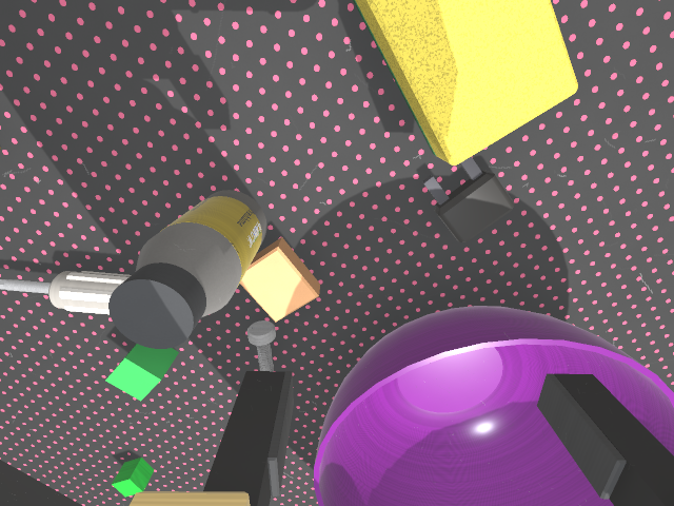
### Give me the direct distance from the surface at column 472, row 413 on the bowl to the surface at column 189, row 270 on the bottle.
Estimated: 25 centimeters.

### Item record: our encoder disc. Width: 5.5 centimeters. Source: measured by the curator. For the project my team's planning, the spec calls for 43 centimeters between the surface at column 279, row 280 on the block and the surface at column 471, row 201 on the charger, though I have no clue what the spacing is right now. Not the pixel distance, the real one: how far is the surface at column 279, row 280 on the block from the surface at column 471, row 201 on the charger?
About 12.2 centimeters, straight-line.

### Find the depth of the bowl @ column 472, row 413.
Its depth is about 27.1 centimeters.

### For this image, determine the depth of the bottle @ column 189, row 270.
The camera is 13 centimeters from the bottle @ column 189, row 270.

